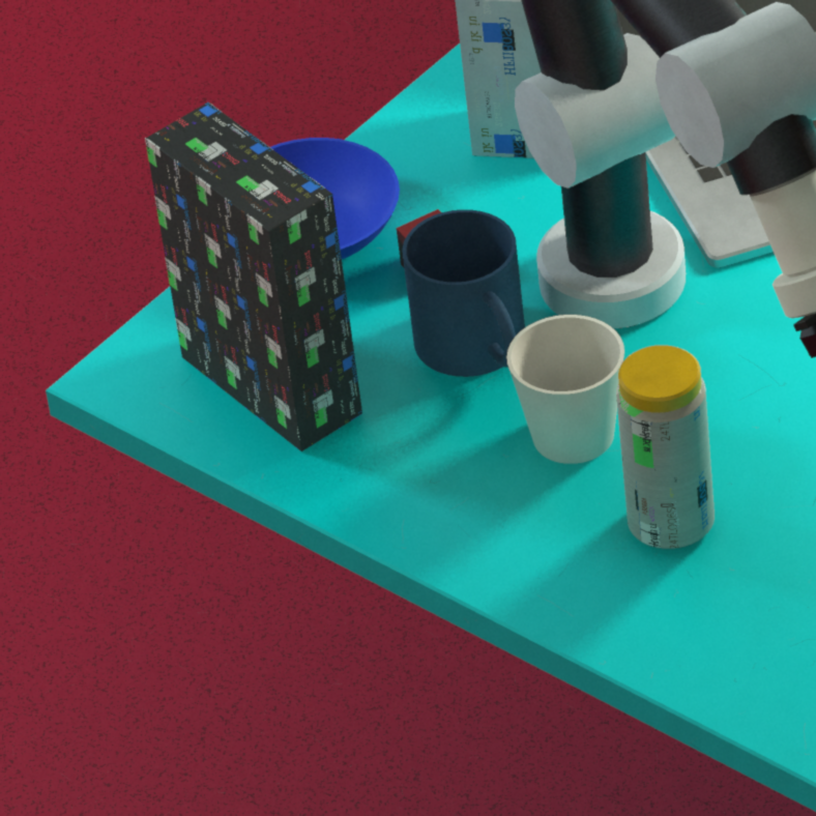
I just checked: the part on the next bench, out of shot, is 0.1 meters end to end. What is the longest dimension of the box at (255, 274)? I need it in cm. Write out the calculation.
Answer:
Depth ~ 371.8 cm
Edge pixels: (230, 118), (284, 437)
Span in the image = sqrt((284 - 230)**2 + (437 - 118)**2) = 324 px
Focal length ~ 5000 px
Real span = depth * span in the image / focal length = 371.8 * 324 / 5000 = 24.1 cm
